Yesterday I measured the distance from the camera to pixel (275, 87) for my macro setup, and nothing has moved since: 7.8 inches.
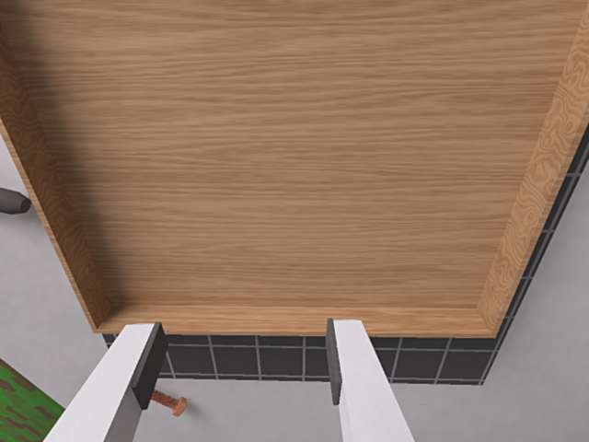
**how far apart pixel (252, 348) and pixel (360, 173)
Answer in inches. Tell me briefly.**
7.9 inches

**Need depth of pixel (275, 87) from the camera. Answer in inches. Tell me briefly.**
7.8 inches.

